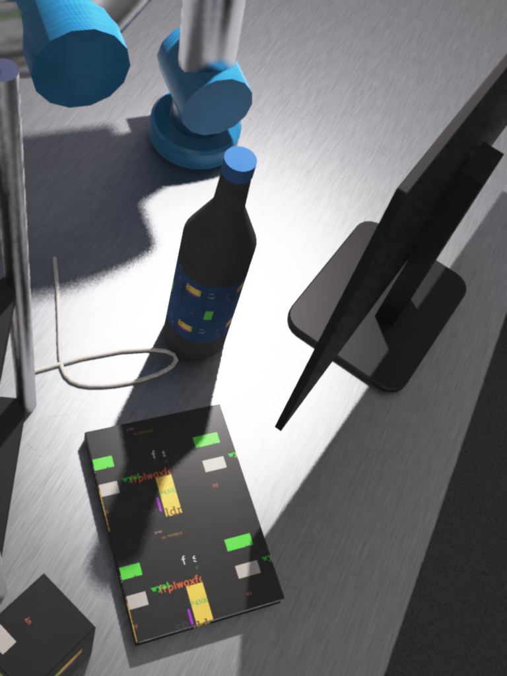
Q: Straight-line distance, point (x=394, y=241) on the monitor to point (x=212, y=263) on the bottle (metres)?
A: ~0.224m
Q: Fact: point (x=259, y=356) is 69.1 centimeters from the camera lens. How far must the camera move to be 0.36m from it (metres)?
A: 0.331m
